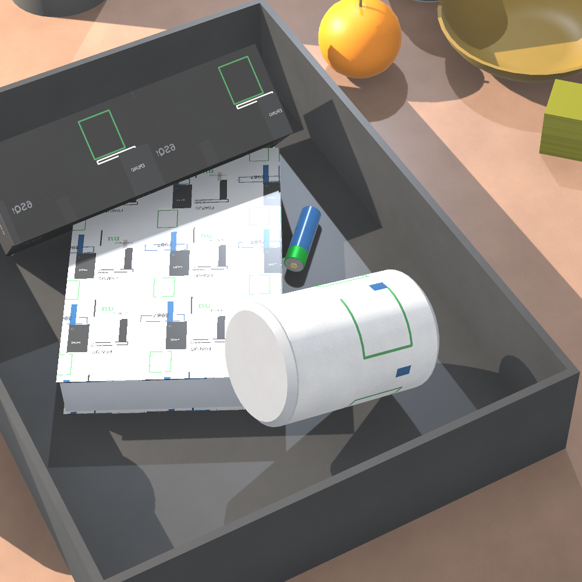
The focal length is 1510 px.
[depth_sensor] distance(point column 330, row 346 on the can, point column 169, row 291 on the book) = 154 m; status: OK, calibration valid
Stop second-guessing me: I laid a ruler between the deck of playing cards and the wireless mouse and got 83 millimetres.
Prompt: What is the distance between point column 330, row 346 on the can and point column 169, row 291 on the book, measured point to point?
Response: Roughly 154 millimetres. The 154 m figure must have the wrong number or unit.

